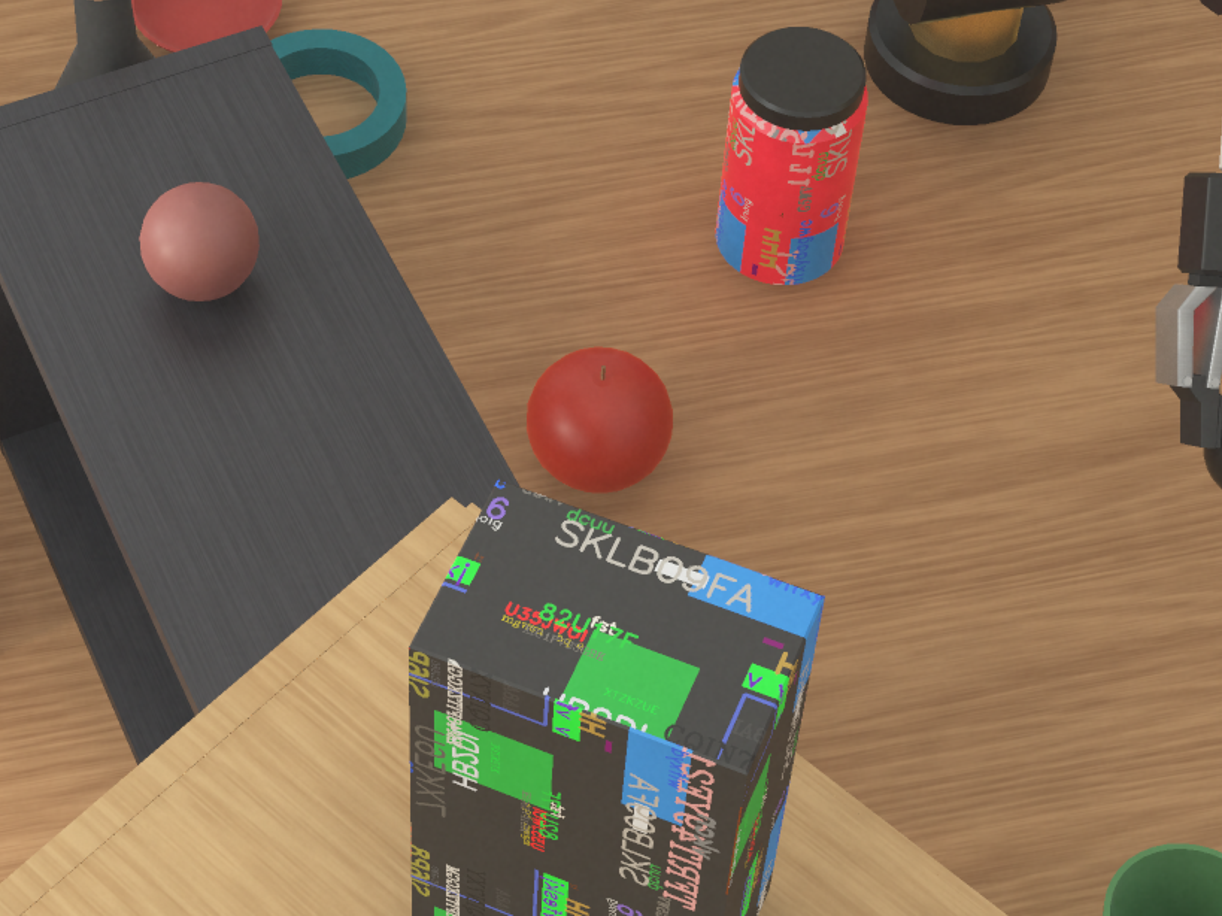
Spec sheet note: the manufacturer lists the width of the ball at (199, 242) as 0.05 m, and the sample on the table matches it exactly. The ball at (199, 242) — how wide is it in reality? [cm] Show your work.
Physical span = 5.0 cm, as given
Answer: 5.0 cm
